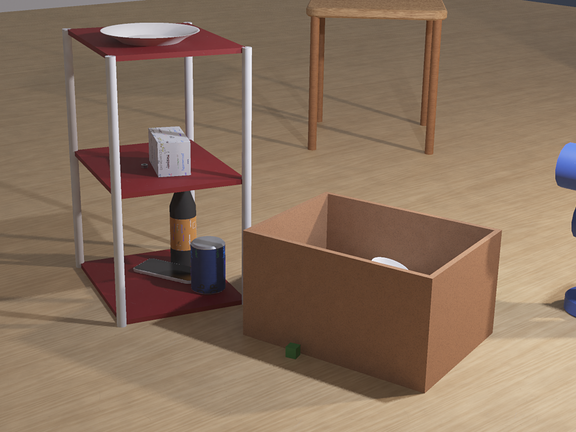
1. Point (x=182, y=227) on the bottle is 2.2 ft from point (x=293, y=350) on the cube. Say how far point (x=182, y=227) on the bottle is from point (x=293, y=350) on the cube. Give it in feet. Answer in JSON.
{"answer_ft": 2.2}
